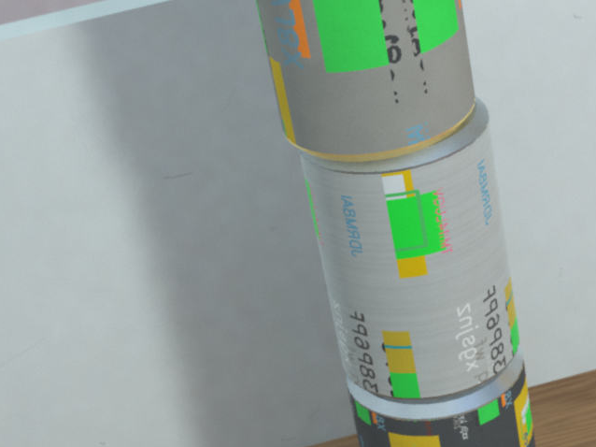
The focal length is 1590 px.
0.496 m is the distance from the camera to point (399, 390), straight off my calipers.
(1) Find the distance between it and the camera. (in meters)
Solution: 0.496 m.
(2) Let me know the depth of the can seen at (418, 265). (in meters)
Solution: Roughly 0.472 m.
